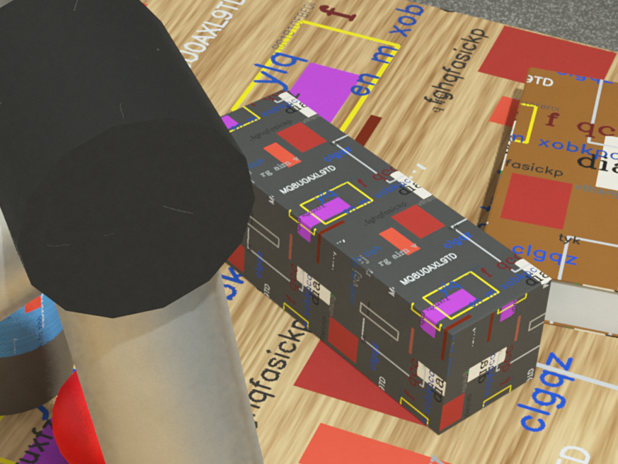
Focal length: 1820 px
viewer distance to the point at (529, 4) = 2923 millimeters
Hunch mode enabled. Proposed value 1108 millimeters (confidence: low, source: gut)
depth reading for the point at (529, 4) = 2923 millimeters
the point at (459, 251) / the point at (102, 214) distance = 446 millimeters
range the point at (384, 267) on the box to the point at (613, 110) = 256 millimeters
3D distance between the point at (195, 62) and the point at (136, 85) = 680 millimeters
